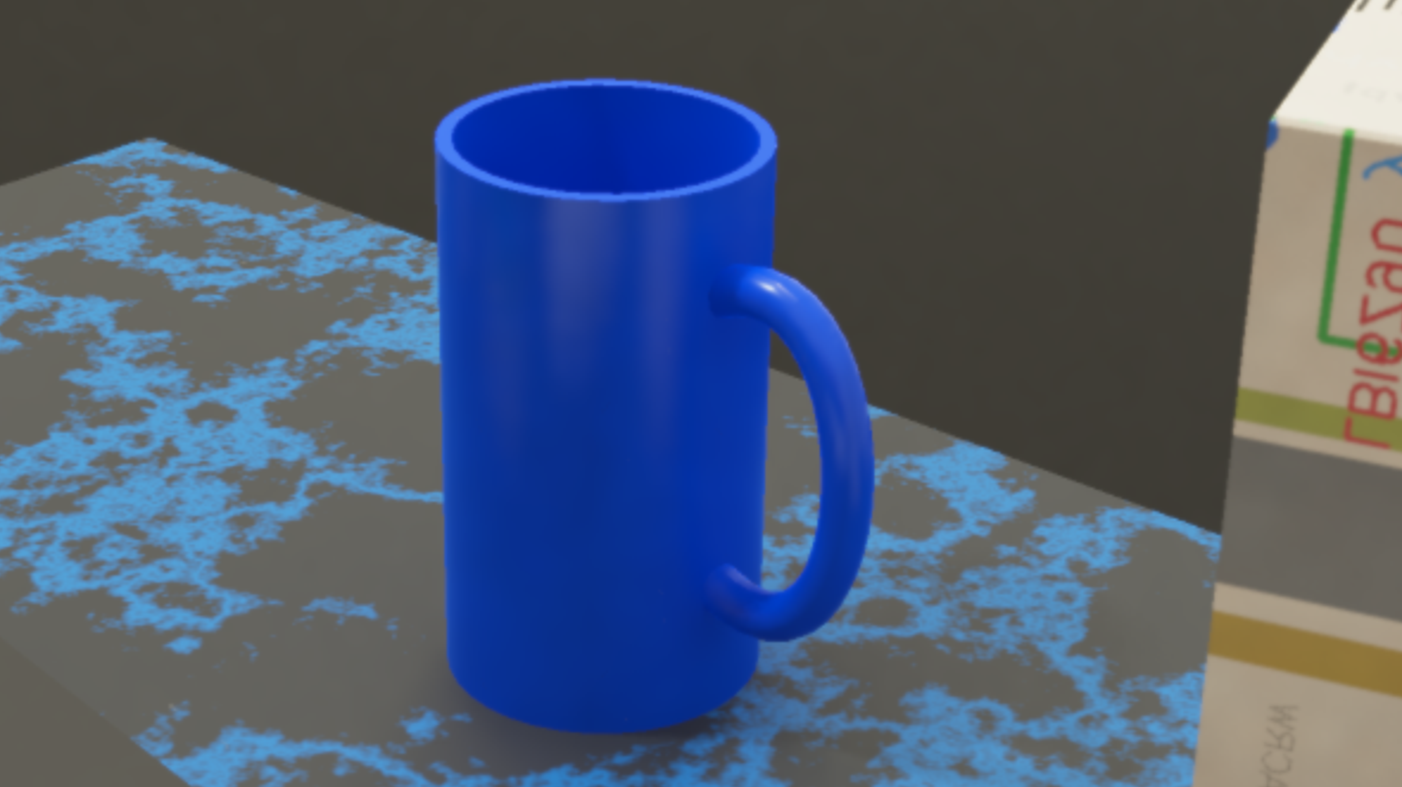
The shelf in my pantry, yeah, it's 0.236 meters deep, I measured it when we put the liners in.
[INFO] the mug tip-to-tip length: 0.129 meters
